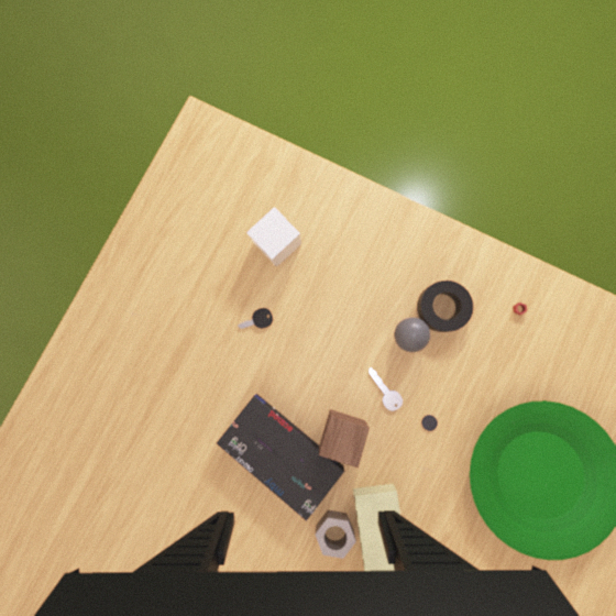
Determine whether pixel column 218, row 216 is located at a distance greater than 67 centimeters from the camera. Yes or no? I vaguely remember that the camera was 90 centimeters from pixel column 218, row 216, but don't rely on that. no
